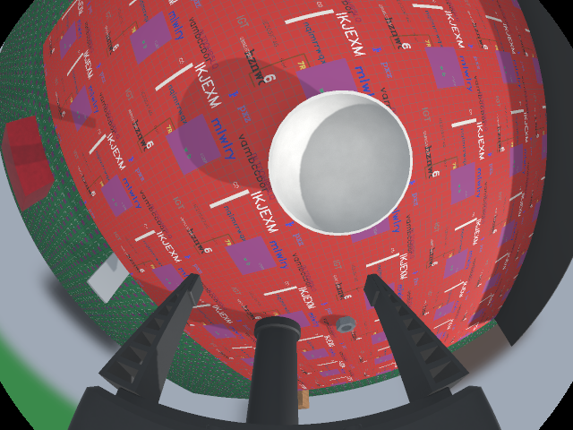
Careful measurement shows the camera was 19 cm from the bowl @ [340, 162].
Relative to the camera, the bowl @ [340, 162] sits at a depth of 19 cm.
